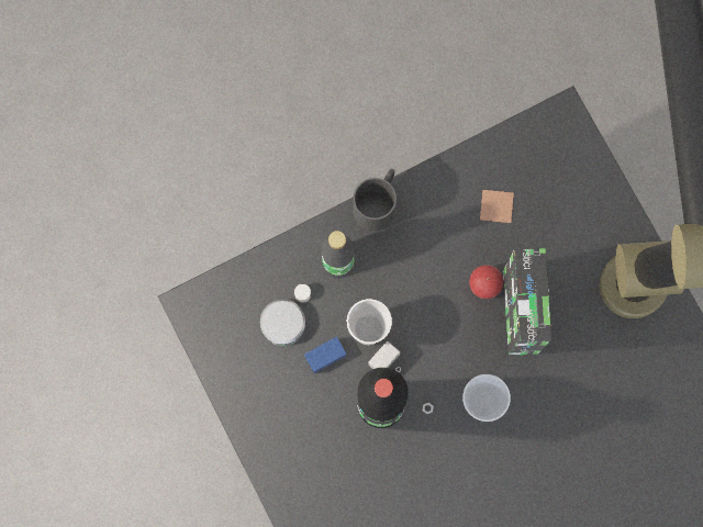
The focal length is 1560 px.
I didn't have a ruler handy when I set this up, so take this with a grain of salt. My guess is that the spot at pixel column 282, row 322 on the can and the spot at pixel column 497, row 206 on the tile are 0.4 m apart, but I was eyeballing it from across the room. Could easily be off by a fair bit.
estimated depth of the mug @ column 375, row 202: 2.99 m
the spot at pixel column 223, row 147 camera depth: 3.68 m
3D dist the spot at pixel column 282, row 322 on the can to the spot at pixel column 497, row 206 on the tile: 0.47 m
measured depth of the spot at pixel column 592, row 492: 2.89 m
